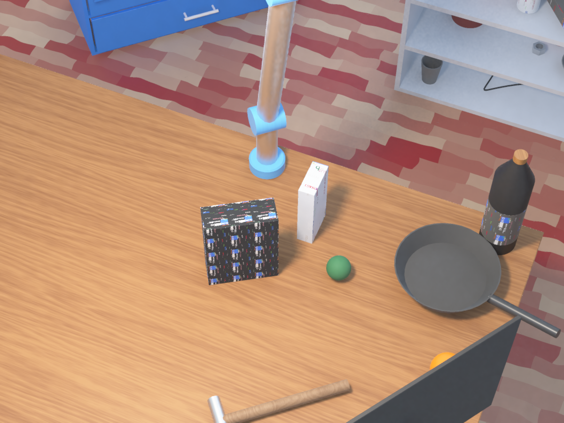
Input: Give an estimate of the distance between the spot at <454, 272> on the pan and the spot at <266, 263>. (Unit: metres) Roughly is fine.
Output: 0.4
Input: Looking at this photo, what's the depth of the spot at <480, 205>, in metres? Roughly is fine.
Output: 3.4
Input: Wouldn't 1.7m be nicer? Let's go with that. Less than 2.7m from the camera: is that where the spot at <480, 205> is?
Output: No
